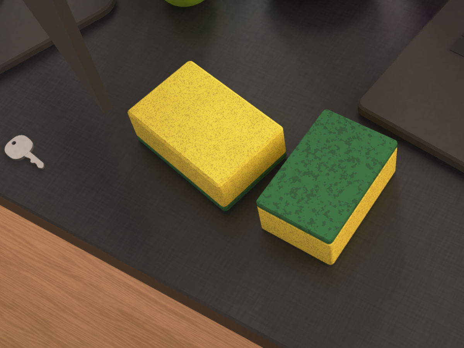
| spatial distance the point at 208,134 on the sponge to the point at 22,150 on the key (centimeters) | 18 |
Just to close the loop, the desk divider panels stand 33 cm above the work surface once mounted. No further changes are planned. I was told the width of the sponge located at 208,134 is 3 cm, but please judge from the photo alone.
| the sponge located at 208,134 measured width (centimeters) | 8 |
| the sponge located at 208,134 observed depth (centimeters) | 61 |
